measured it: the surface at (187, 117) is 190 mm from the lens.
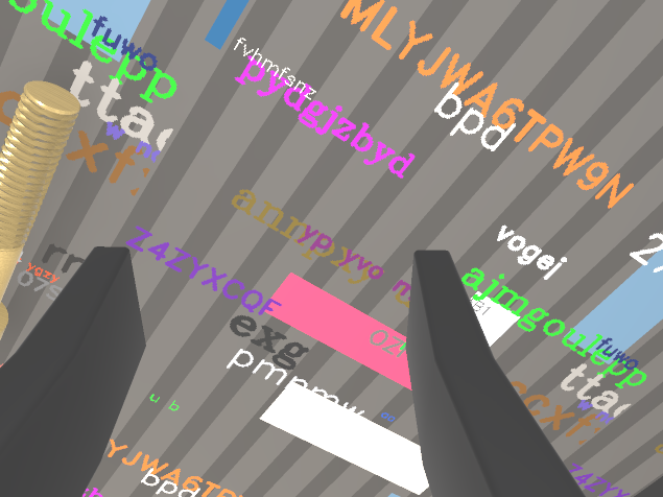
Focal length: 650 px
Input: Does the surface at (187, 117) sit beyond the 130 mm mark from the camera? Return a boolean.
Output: true
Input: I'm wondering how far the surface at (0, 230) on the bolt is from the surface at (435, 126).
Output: roughly 130 mm
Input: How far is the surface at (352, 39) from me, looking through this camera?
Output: roughly 178 mm
